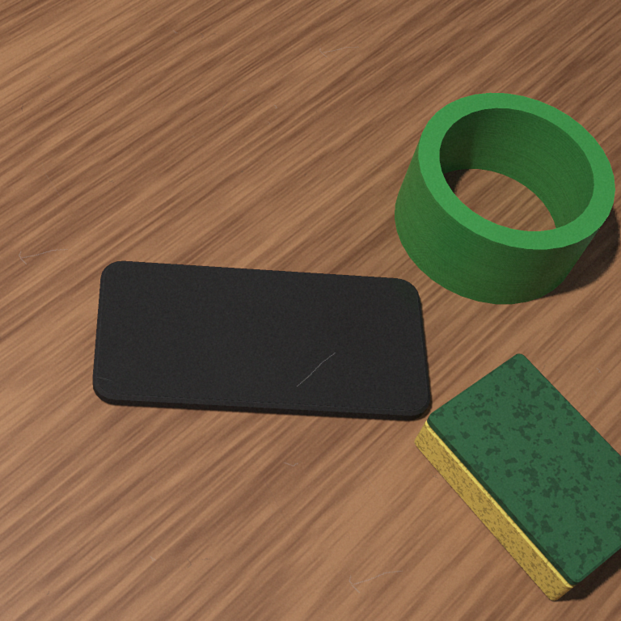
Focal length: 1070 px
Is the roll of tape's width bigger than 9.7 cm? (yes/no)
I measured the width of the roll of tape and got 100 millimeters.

yes

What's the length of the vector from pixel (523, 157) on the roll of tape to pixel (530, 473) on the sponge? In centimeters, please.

20.3

